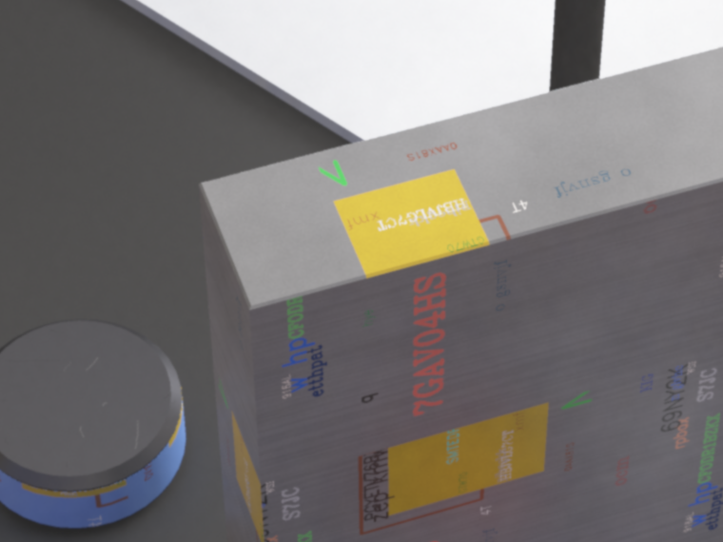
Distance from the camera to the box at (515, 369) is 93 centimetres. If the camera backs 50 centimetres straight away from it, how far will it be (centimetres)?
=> 143 centimetres.
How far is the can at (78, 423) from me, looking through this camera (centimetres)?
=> 115 centimetres.
